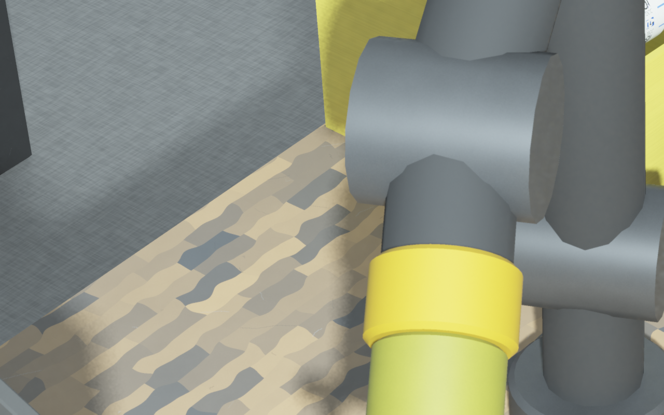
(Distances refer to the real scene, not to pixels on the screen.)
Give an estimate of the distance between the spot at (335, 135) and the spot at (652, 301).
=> roughly 0.46 m
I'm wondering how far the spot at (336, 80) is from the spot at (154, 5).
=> roughly 2.08 m
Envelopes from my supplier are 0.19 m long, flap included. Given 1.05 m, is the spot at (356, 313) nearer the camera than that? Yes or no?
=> no
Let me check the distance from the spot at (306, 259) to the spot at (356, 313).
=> roughly 0.07 m
